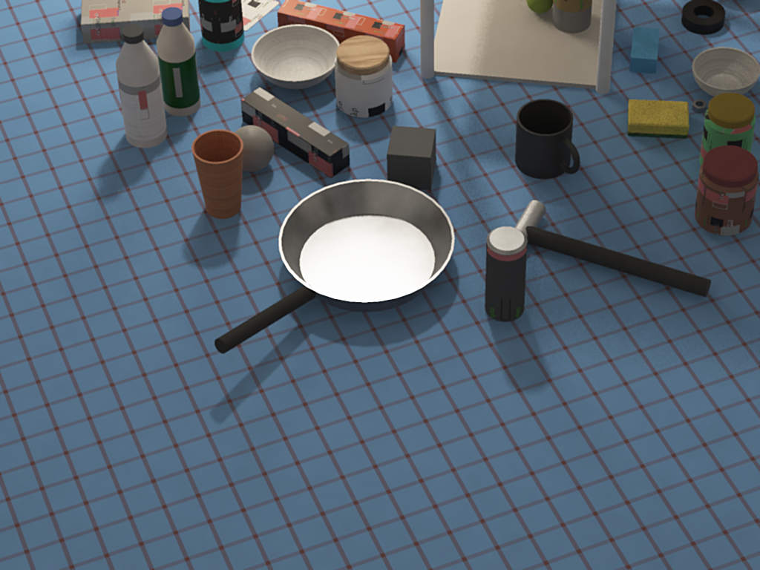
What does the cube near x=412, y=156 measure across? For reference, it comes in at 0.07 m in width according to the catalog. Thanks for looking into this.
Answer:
It's 0.07 m.
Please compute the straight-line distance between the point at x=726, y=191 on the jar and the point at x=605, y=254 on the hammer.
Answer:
Straight line: 0.19 m.
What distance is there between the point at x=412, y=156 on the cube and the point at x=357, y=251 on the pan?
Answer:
Straight line: 0.16 m.
